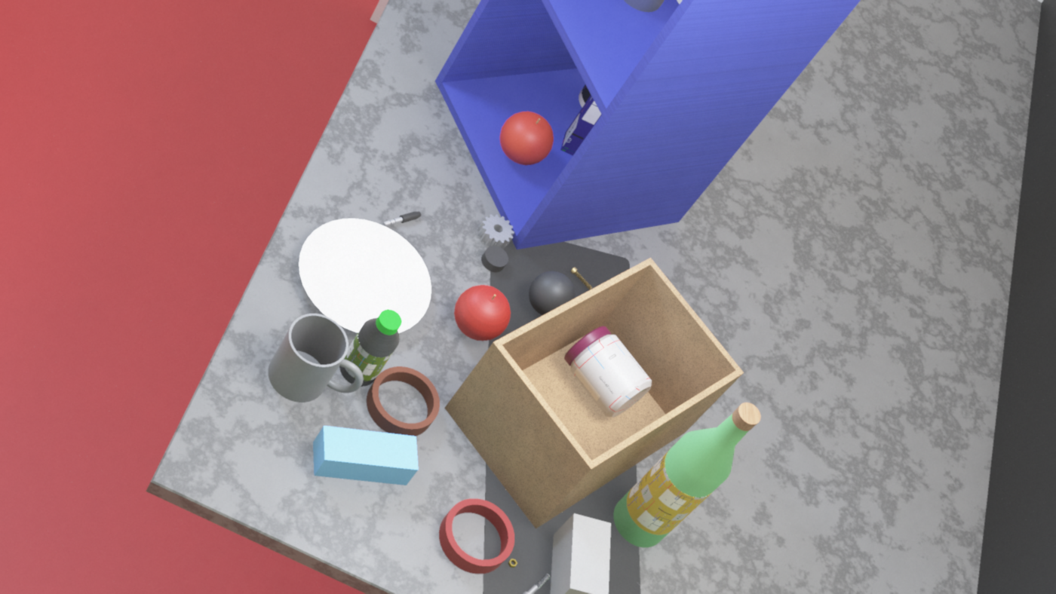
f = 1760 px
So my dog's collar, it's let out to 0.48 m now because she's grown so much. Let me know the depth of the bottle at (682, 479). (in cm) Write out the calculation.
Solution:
Real span ≈ 7.4 cm
Endpoints: (668, 451), (710, 493)
Span in pixels = √((710 - 668)² + (493 - 451)²) = 59 px
Depth = focal length × real span / span in pixels = 1760 × 7.4 / 59 = 220.7 cm
